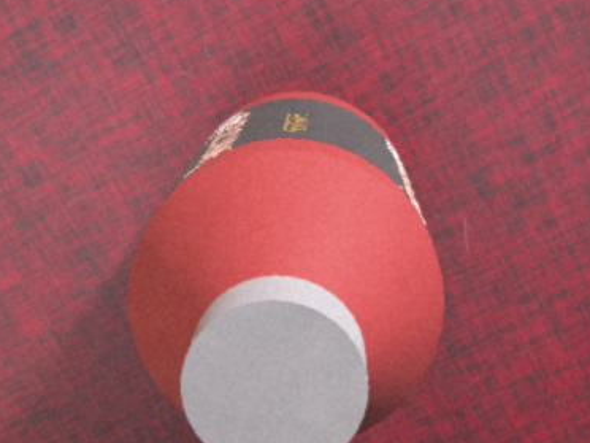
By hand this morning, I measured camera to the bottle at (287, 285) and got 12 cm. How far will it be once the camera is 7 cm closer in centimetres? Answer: 5
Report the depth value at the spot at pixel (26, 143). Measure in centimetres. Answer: 21.1
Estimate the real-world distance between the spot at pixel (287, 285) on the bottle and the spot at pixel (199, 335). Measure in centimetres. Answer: 1.2
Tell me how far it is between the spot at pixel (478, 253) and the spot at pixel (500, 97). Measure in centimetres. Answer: 3.3
